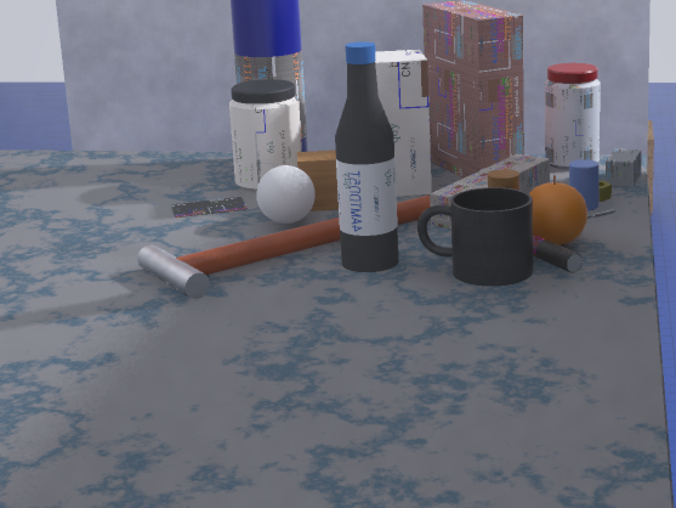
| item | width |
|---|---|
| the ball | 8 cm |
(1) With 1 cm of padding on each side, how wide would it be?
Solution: 10 cm.
